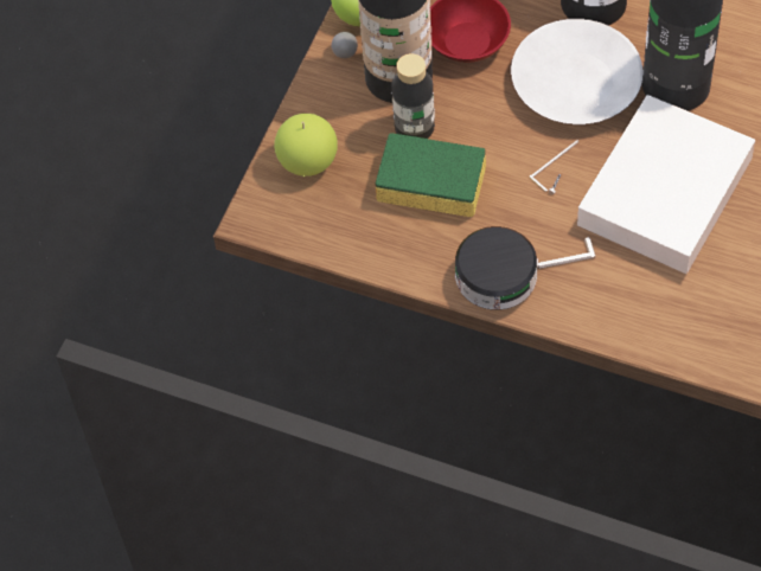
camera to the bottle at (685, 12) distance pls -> 207 cm
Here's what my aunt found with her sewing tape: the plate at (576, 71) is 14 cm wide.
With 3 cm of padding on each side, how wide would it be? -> 20 cm
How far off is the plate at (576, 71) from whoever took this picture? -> 220 cm
